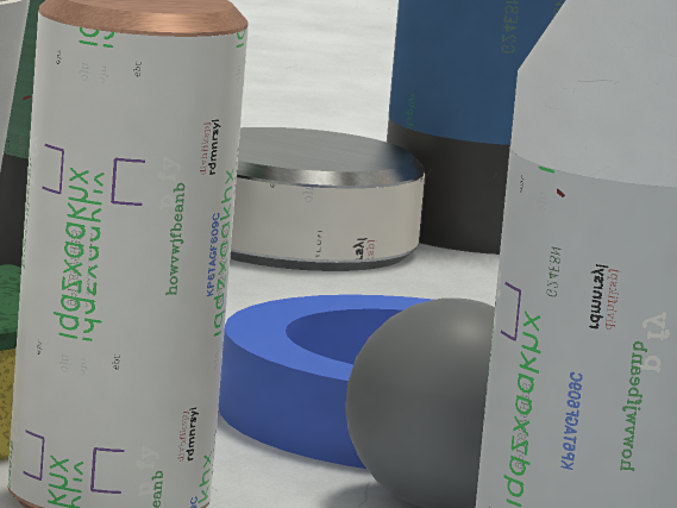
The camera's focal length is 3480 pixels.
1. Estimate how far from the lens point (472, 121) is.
124 cm
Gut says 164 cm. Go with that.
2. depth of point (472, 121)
124 cm
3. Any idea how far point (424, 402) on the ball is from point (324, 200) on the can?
29 cm
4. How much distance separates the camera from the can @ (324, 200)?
119 cm
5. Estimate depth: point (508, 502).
84 cm
